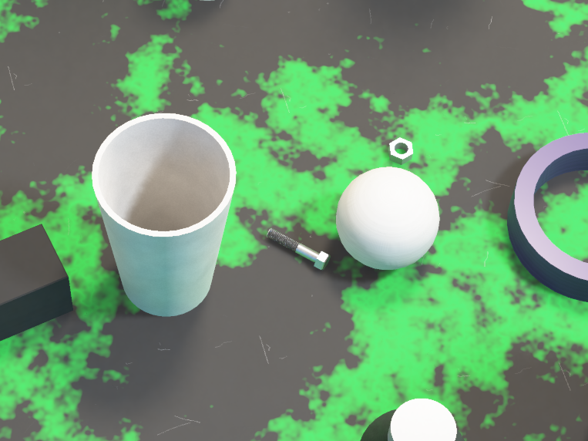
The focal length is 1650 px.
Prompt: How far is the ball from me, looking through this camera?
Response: 88.4cm or so.

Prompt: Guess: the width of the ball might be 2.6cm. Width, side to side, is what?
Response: Maybe 5.5cm.

